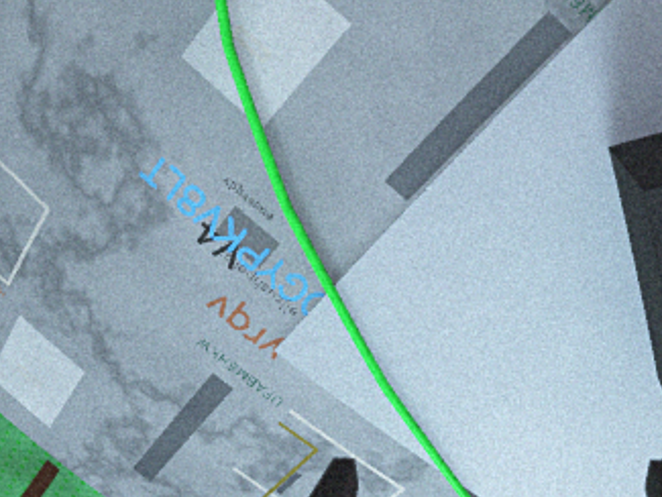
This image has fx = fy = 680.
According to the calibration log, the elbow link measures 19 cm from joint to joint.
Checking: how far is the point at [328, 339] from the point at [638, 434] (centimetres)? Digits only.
15.1
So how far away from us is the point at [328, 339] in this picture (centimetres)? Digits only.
29.4
